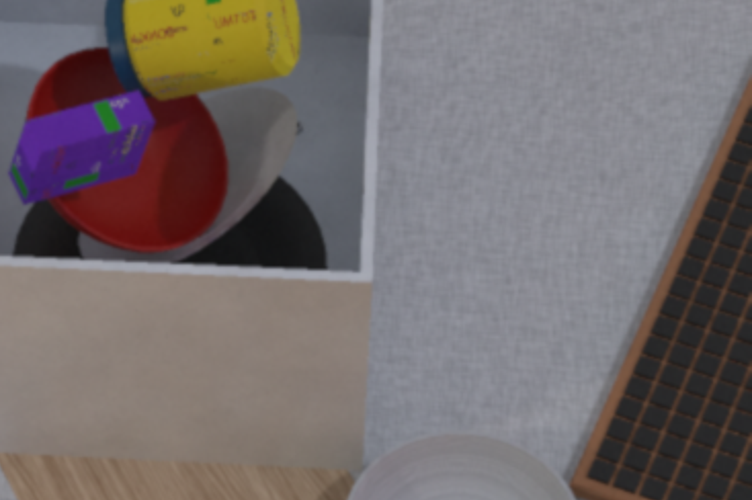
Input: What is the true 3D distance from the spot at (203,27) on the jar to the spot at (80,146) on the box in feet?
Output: About 0.4 ft
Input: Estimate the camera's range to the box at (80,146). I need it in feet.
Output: About 8.6 ft
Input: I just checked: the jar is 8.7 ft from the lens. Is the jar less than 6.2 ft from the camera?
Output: No
